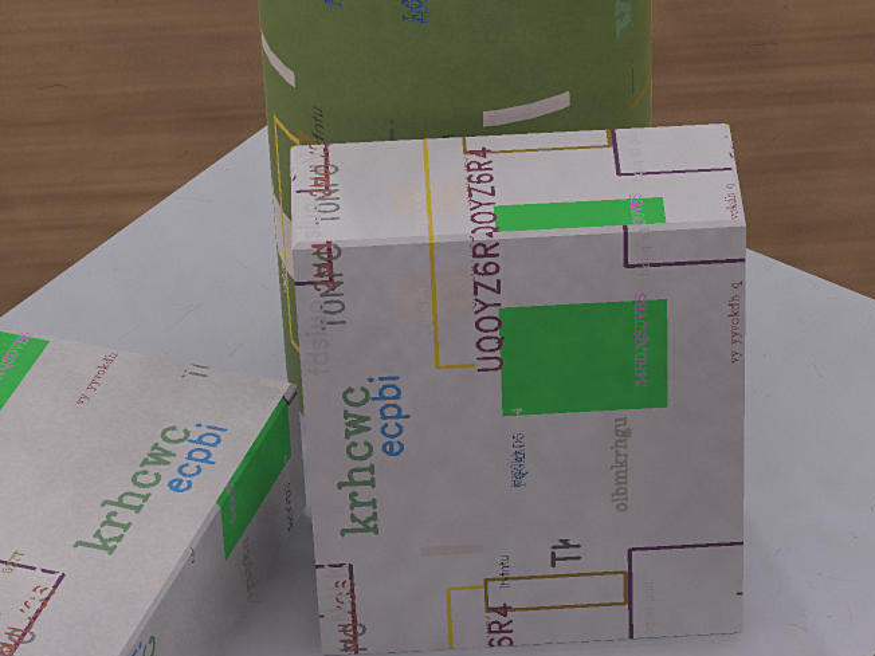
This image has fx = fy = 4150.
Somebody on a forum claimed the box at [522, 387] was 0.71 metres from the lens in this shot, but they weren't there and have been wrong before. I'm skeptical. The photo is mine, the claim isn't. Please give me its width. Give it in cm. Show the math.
Depth ≈ 65.7 cm
Edge pixels: (304, 401), (744, 378)
Apparent span = sqrt((744 - 304)^2 + (401 - 378)^2) = 441 px
Actual span = depth * apparent span / focal length = 65.7 * 441 / 4150 = 7.0 cm
